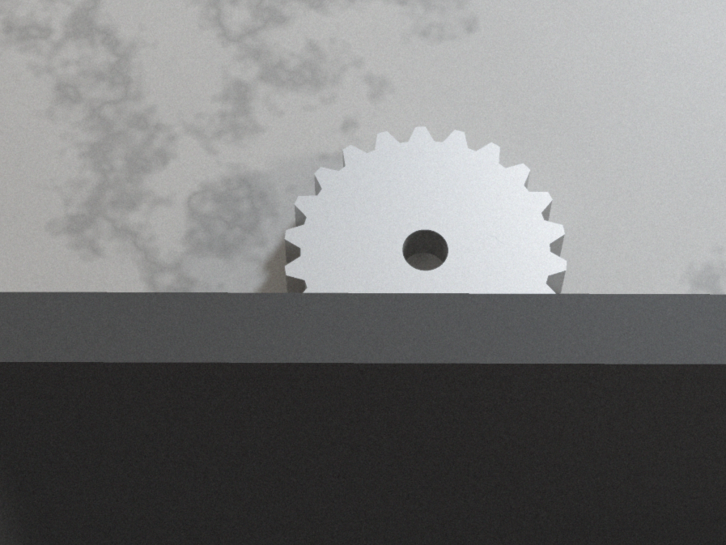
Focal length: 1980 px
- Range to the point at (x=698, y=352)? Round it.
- 23 cm.
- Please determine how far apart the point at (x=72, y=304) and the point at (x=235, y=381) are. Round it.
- 2 cm.
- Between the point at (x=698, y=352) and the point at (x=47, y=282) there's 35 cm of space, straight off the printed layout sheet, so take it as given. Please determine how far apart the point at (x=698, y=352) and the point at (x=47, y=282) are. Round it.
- 35 cm.
